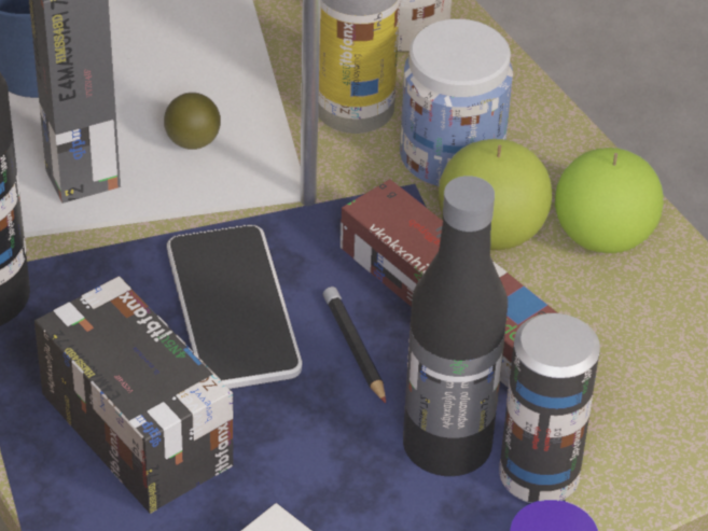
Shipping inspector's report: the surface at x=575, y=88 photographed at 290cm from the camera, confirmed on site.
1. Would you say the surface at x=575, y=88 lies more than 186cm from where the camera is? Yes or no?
yes
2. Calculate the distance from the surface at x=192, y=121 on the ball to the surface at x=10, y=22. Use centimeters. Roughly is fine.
I get 15cm.
